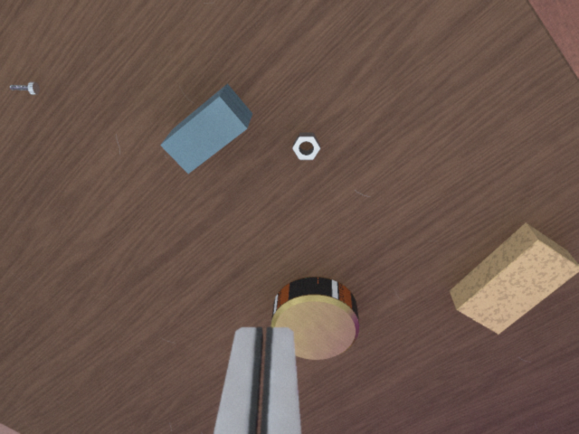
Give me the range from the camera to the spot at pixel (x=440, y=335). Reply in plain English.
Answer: Depth: 47.9cm.
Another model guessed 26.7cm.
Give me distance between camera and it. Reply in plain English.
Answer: About 47.9cm from the camera.
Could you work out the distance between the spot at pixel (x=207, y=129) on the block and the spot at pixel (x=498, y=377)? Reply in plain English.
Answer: I'd say 41.6cm.
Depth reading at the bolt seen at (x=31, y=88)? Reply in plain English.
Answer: 35.3cm.
